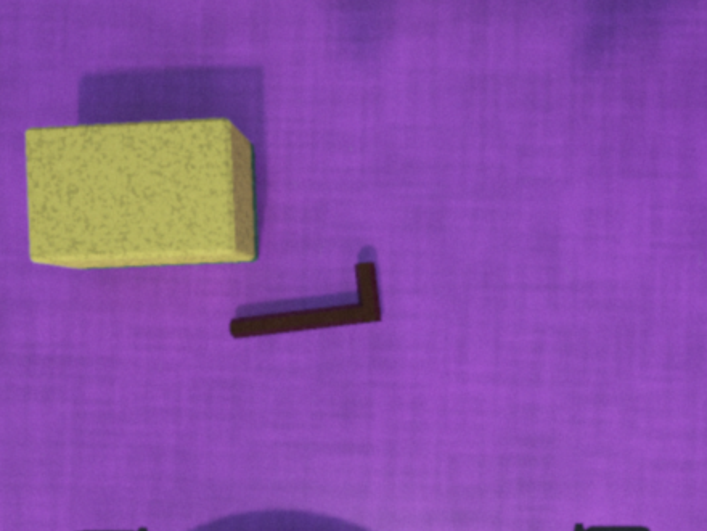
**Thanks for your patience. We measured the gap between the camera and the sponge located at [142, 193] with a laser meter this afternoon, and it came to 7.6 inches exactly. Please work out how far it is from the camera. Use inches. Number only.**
7.6

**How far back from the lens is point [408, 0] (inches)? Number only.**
8.5

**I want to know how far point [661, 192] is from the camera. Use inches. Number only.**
7.7

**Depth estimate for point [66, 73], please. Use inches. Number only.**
9.1

